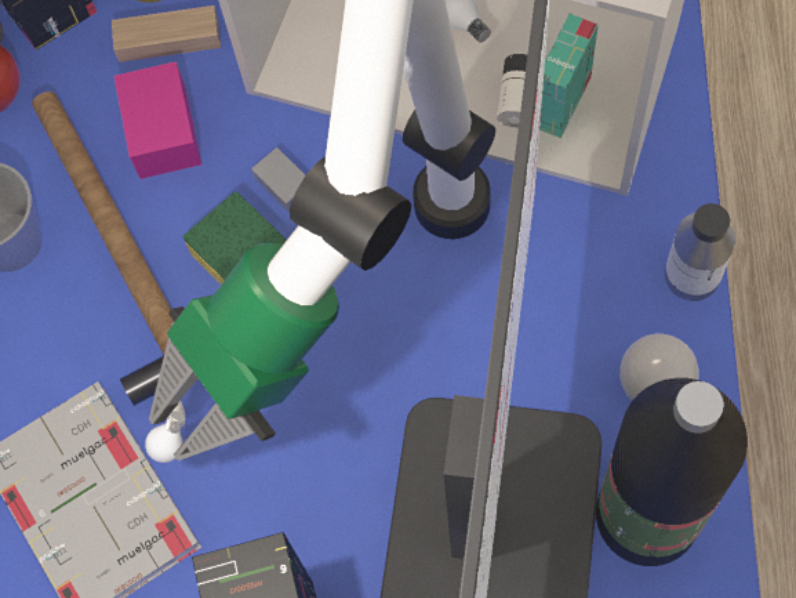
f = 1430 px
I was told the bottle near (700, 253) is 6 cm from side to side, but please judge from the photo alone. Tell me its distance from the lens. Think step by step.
Physical span ≈ 4.7 cm
Edge pixels: (674, 243), (727, 261)
Span in pixels = √((727 - 674)² + (261 - 243)²) = 56 px
Depth = focal length · physical span / span in pixels = 1430 · 4.7 / 56 = 120.0 cm
